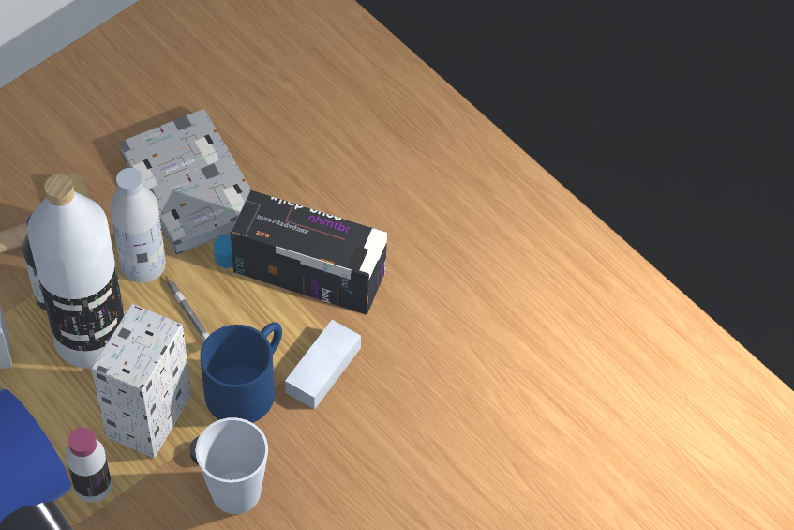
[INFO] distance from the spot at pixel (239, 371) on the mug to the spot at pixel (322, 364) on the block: 0.1m
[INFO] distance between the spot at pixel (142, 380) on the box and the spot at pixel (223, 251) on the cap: 0.3m
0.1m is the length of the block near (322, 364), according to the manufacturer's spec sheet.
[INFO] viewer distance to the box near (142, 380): 1.9m
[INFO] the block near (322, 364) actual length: 0.1m
